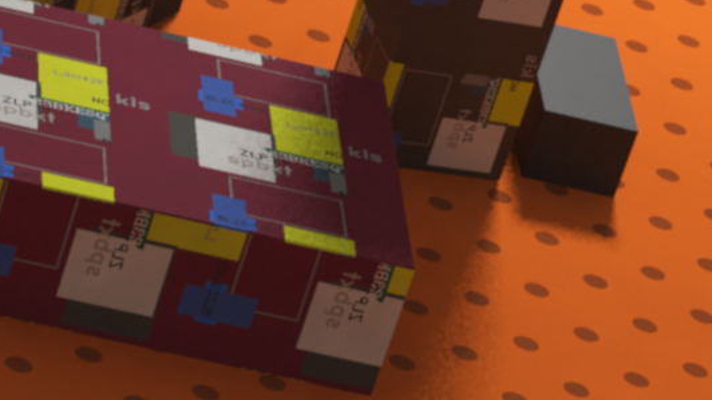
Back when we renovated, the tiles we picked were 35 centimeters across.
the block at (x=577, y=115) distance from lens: 219 centimeters
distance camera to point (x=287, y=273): 196 centimeters
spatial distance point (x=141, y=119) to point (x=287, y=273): 10 centimeters
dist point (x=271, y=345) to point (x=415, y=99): 22 centimeters
